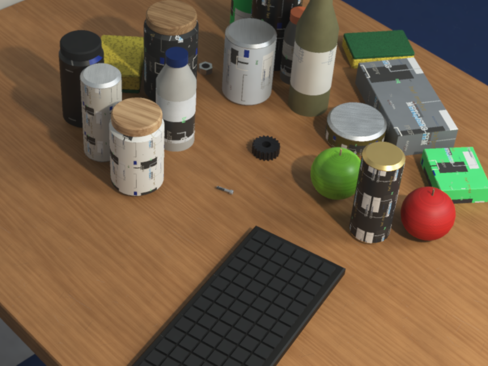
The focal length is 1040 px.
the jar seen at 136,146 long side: 0.13 meters.
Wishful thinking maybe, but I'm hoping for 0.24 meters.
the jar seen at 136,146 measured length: 0.13 meters.
